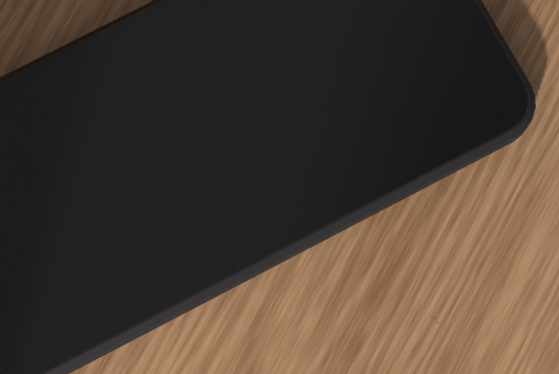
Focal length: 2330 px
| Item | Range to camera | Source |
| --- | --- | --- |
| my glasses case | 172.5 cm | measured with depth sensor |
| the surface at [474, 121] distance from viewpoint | 54.6 cm |
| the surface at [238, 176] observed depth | 54 cm |
